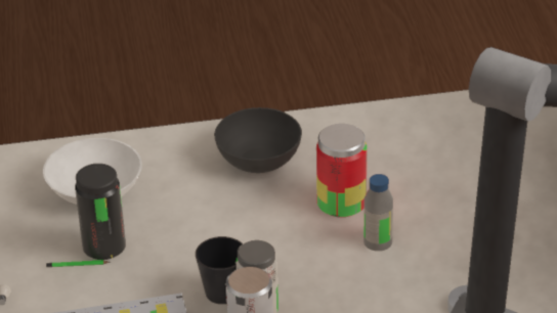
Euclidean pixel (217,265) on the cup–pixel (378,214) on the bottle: 26 cm
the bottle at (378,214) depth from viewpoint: 269 cm
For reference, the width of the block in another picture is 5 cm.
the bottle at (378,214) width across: 4 cm
